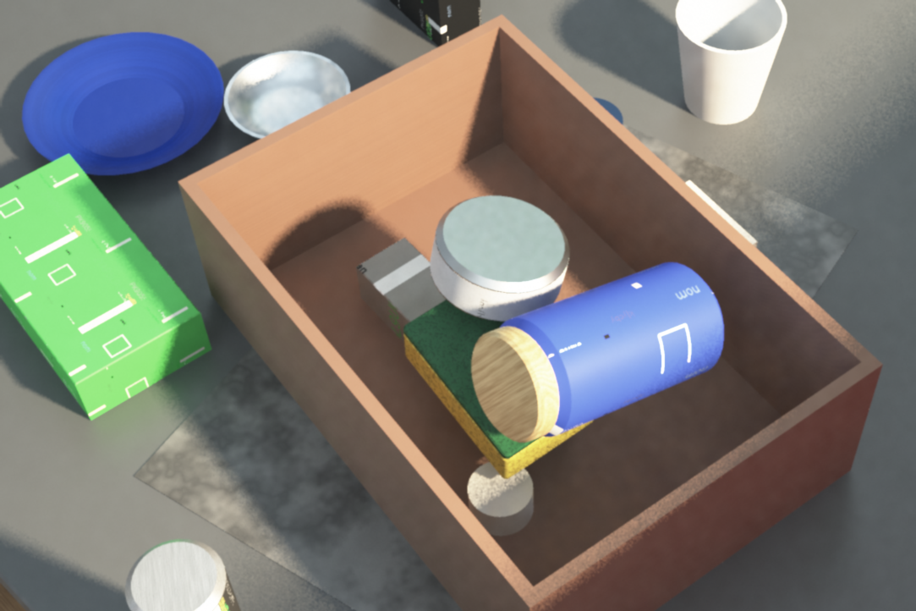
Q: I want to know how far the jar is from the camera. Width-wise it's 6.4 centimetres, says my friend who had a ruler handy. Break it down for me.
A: Actual size = 6.4 cm (as stated)
Edge pixels: (576, 294), (619, 408)
Apparent size = sqrt((619 - 576)^2 + (408 - 294)^2) = 122 px
Focal length: about 1530 px
Distance = focal length * actual size / apparent size = 1530 * 6.4 / 122 = 80.3 cm
